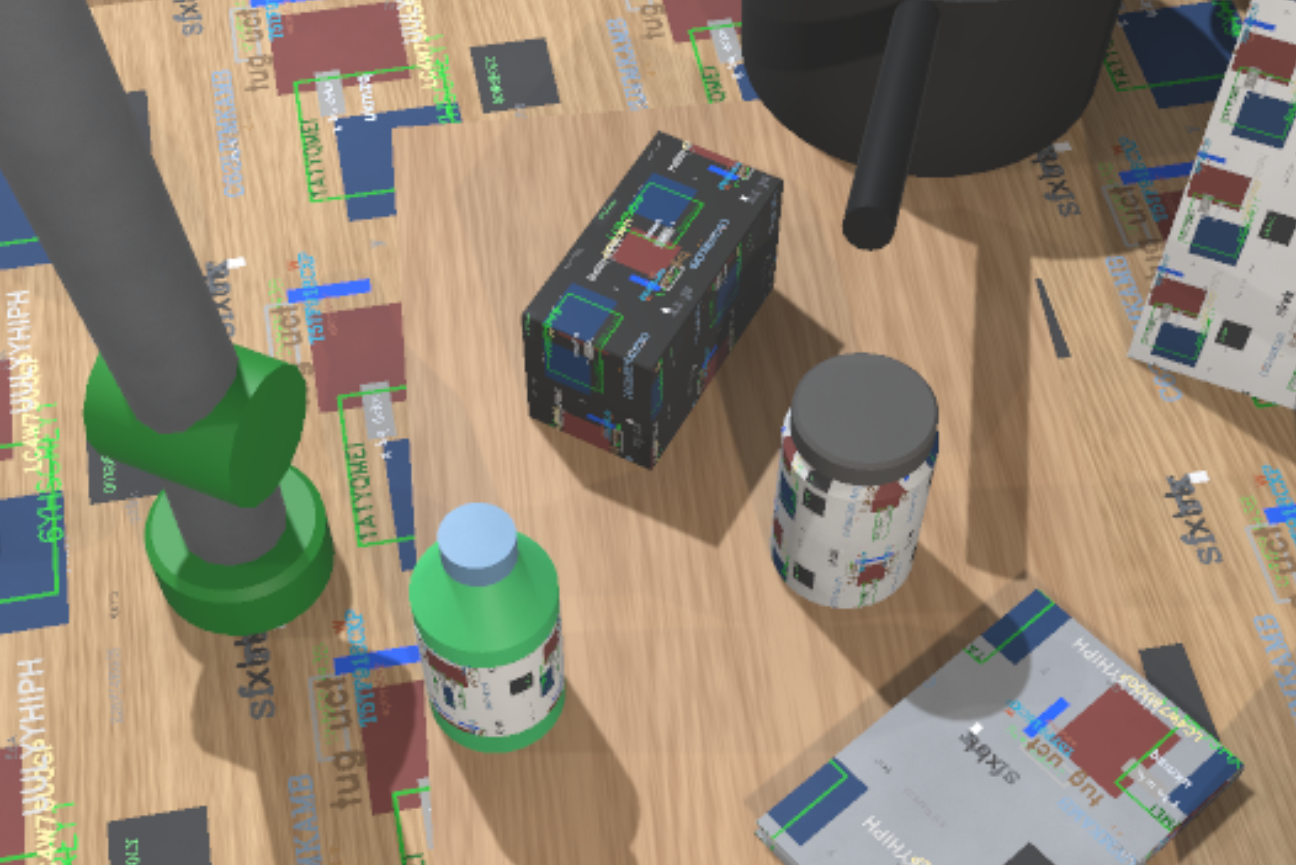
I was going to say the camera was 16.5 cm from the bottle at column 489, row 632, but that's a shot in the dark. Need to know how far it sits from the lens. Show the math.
Real span ≈ 5.6 cm
Opposite edges: (417, 633), (560, 622)
Apparent span = √((560 − 417)² + (633 − 622)²) = 143 px
Focal length ≈ 1880 px
Distance = focal length × real span / apparent span = 1880 × 5.6 / 143 = 73.6 cm
